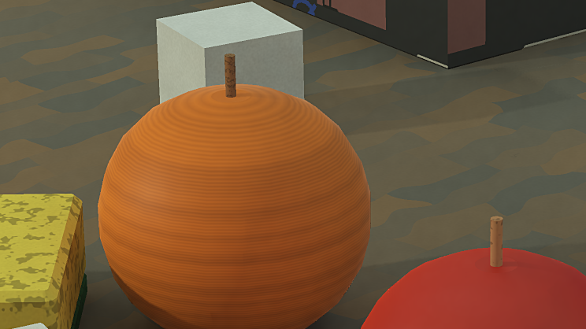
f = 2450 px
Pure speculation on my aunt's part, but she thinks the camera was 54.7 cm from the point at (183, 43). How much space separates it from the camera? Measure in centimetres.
71.8 cm.
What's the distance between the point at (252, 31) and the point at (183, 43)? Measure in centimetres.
2.1 cm.
